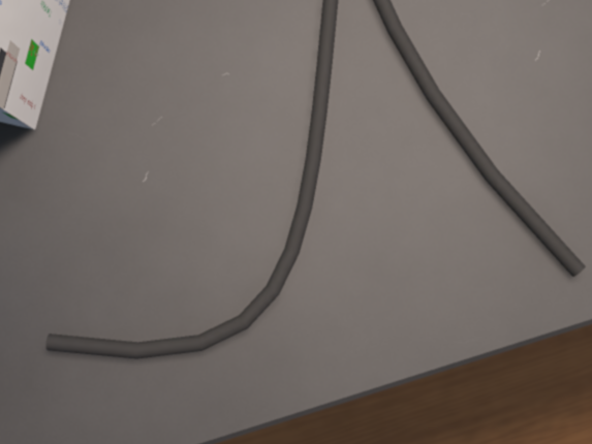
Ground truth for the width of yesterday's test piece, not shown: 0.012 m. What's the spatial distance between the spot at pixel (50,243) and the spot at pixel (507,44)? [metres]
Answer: Straight line: 0.19 m.
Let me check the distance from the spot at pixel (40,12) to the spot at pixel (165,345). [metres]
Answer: Roughly 0.13 m.
